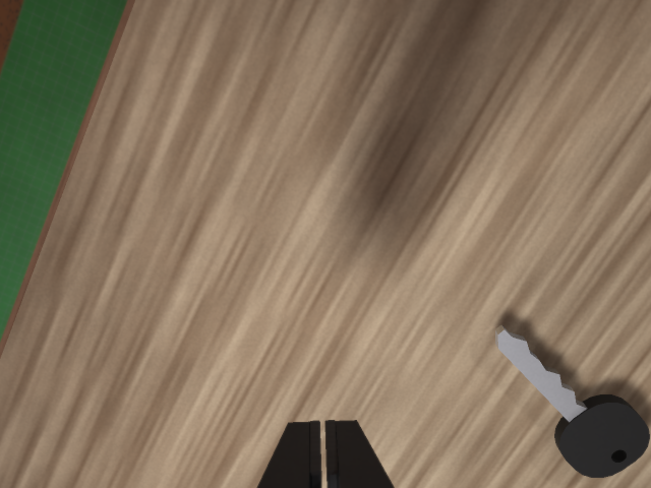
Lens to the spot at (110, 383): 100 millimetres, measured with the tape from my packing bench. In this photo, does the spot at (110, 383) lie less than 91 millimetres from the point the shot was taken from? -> no
